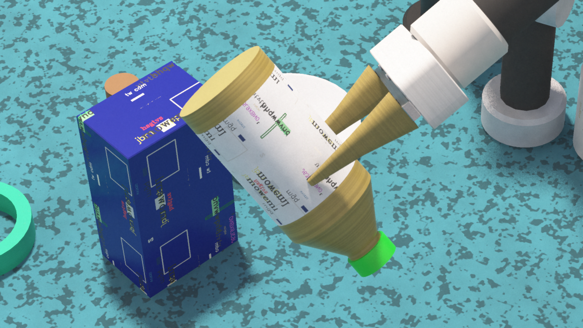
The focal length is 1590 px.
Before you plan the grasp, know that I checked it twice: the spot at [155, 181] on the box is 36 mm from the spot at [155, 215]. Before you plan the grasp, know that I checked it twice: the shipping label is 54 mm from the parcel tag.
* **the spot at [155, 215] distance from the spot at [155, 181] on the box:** 36 mm
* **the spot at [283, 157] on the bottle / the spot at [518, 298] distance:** 417 mm
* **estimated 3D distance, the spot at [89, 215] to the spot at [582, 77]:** 450 mm
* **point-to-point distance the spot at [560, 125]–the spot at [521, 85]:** 63 mm
